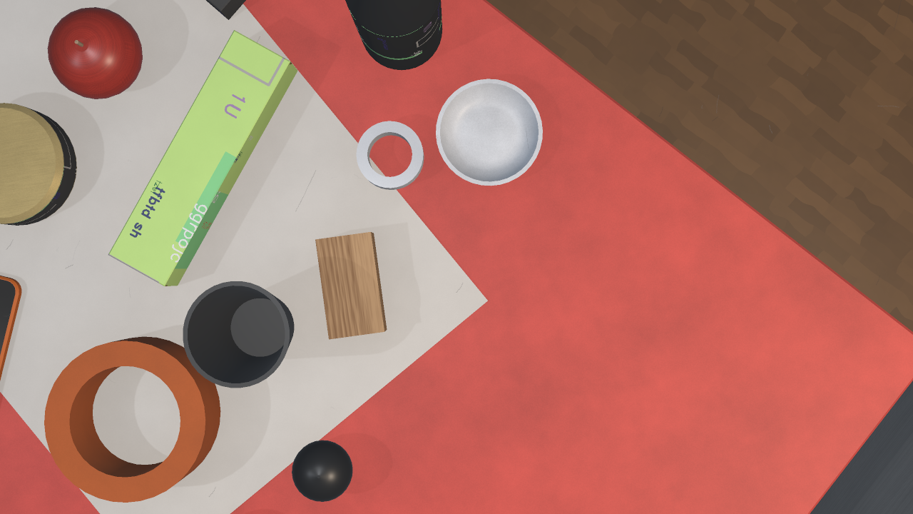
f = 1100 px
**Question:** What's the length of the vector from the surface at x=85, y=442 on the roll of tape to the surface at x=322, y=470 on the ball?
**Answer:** I'd say 6.7 inches.

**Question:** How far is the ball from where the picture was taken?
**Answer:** Maybe 29.8 inches.

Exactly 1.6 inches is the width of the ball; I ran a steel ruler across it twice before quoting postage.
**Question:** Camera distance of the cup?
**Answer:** 30.8 inches.

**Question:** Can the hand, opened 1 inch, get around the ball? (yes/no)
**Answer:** No.

